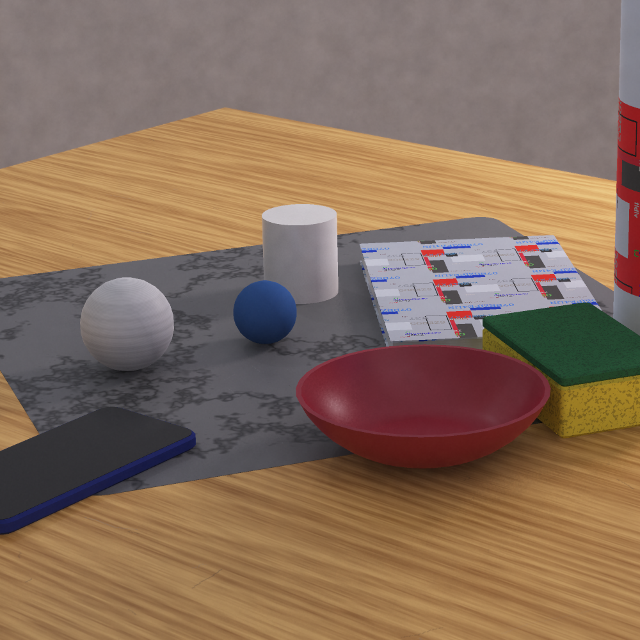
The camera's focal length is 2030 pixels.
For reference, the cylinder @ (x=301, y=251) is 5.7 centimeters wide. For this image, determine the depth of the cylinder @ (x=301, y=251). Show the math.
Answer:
True span ≈ 5.7 cm (as stated)
Edge pixels: (263, 254), (336, 253)
Span in the image = √((336 - 263)² + (254 - 253)²) = 73 px
Depth = focal length × true span / span in the image = 2030 × 5.7 / 73 = 158.5 cm
